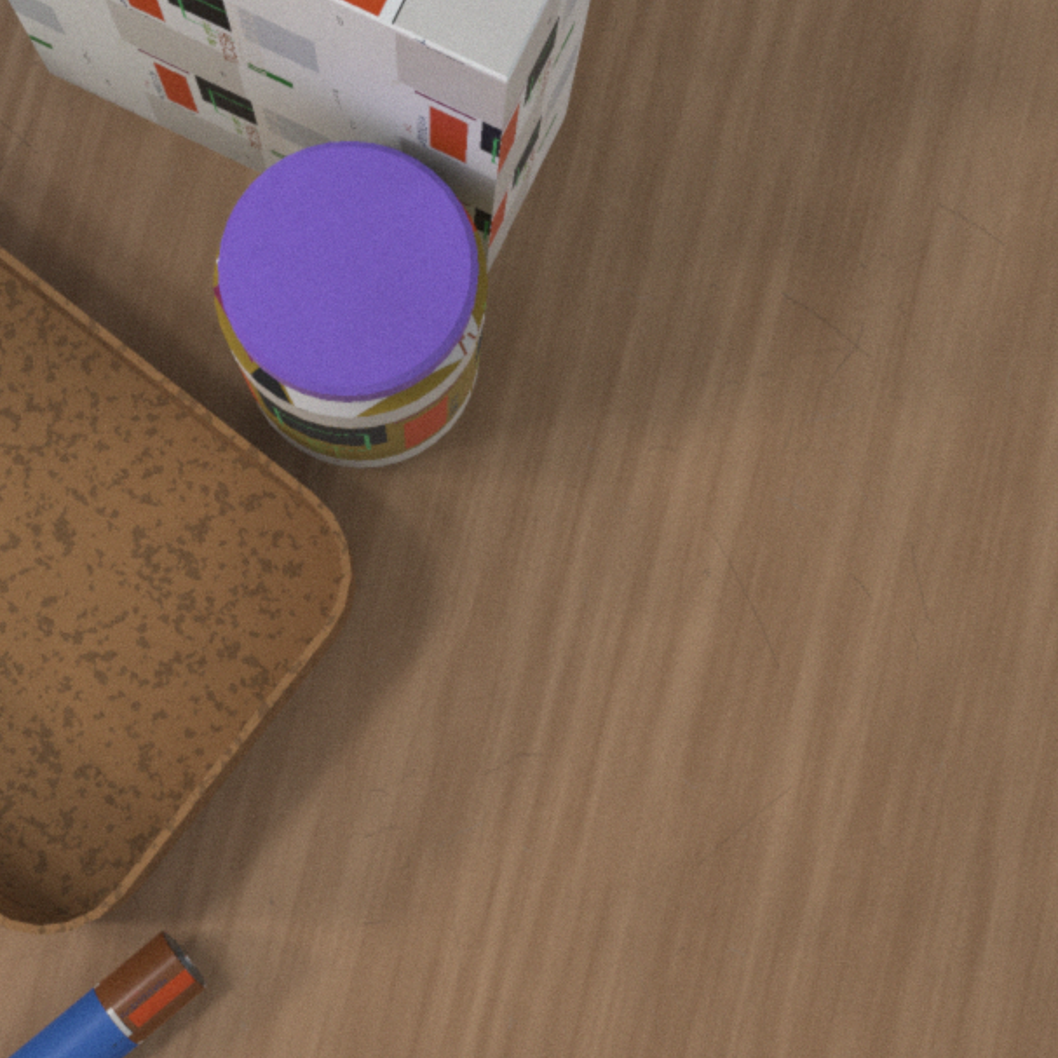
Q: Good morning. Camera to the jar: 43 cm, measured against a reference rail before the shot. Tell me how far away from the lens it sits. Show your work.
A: Depth: about 43.0 cm (from the question)
So the depth is 43.0 cm.
